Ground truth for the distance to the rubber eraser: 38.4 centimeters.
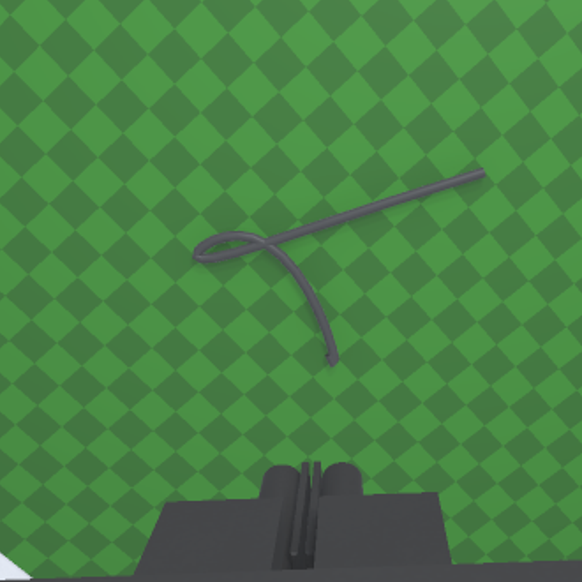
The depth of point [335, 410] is 36.5 centimeters.
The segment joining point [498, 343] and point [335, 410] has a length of 9.3 centimeters.
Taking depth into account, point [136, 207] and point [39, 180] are 4.6 centimeters apart.
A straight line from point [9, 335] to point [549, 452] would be 29.2 centimeters long.
